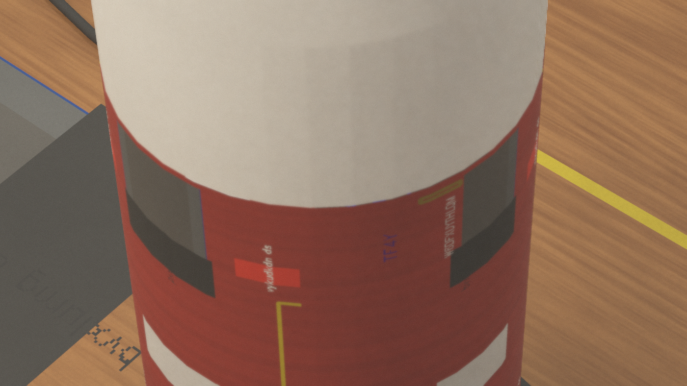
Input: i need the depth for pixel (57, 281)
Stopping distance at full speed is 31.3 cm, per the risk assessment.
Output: Approximately 53.1 cm.
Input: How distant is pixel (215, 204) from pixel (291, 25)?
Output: Approximately 4.5 cm.
